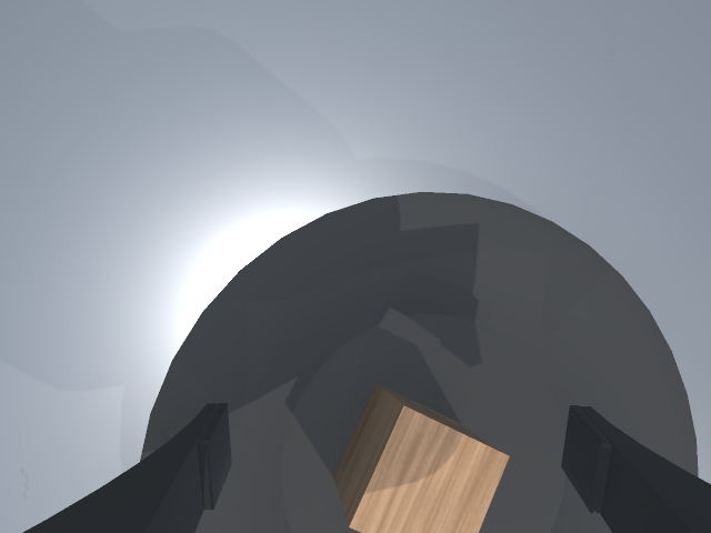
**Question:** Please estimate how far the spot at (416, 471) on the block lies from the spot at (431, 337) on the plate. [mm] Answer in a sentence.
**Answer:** The vector from the spot at (416, 471) on the block to the spot at (431, 337) on the plate has a length of 42mm.

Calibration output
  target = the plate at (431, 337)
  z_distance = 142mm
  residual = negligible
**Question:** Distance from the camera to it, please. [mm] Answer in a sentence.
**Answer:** The distance from the camera to the plate at (431, 337) is 142mm.

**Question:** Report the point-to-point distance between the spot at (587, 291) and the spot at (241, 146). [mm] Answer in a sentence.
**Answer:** Between the spot at (587, 291) and the spot at (241, 146), the distance is 116mm.

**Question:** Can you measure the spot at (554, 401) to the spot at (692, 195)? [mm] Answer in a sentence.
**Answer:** The spot at (554, 401) and the spot at (692, 195) are 94mm apart.

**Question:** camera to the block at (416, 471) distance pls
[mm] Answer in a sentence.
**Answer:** The block at (416, 471) has a depth from the camera of 108mm.

